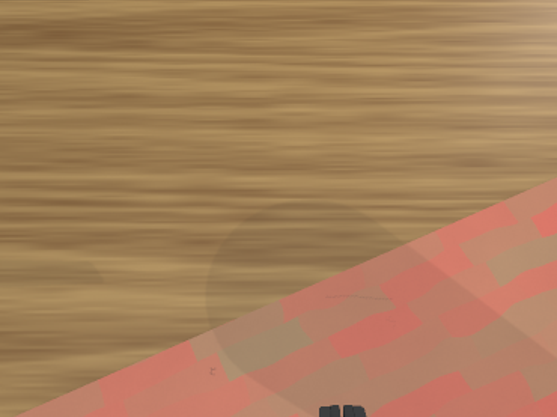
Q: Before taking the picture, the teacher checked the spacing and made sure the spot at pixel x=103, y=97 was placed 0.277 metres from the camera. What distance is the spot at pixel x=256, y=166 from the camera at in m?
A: 0.257 metres
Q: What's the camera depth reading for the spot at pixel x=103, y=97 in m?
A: 0.277 metres
